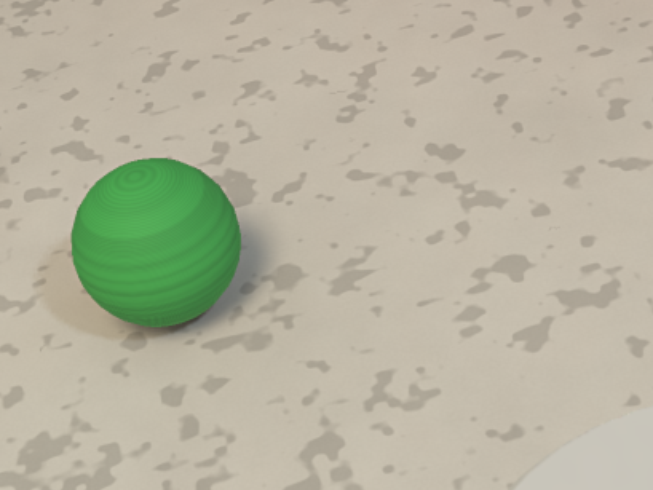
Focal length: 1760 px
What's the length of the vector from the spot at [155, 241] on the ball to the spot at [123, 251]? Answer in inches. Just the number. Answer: 0.3
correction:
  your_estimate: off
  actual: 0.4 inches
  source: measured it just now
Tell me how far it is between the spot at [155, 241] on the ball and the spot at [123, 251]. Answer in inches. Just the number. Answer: 0.4
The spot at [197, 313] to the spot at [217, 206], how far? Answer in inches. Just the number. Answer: 1.4
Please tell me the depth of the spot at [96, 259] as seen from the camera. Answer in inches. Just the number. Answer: 21.2
